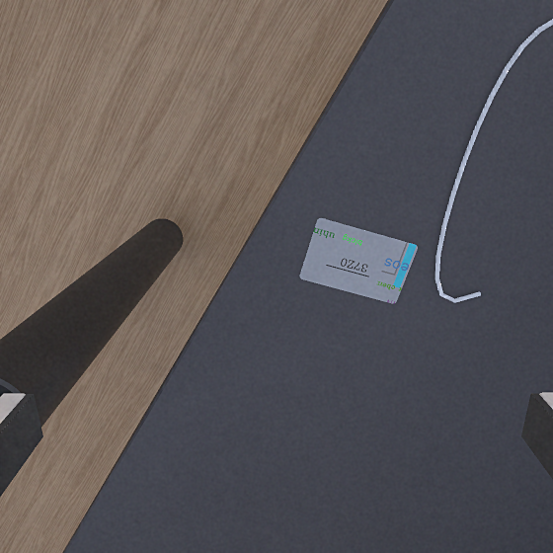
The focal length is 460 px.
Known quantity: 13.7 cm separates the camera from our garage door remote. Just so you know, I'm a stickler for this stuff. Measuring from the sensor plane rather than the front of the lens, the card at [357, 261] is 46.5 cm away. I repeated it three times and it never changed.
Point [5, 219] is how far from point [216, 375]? about 105.7 cm
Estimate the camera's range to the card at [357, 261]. 46.5 cm
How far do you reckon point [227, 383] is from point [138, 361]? about 97.9 cm
